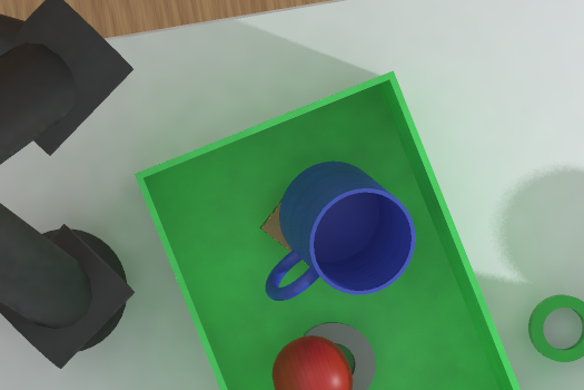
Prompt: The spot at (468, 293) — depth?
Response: 8 feet.

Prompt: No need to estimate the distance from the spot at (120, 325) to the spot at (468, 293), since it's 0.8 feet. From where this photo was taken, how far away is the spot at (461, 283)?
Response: 7.4 feet.

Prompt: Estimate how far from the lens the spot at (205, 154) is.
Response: 7.5 feet.

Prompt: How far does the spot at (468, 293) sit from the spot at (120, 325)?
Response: 0.8 feet.

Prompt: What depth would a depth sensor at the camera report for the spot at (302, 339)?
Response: 7.4 feet.

